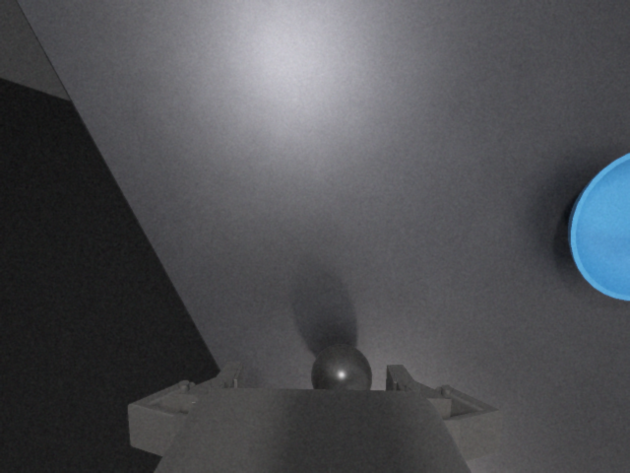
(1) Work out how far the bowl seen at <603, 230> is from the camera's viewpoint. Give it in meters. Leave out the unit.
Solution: 0.219
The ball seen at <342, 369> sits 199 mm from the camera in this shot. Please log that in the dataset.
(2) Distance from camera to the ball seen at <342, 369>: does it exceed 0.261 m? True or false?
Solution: False
